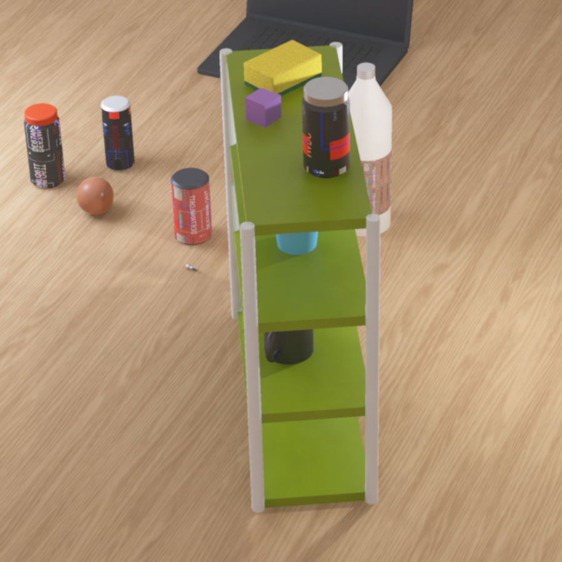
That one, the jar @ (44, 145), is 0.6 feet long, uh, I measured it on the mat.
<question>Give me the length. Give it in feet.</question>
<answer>0.6 feet</answer>
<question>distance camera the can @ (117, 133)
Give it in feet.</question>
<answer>13.6 feet</answer>
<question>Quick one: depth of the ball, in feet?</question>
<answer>13.2 feet</answer>
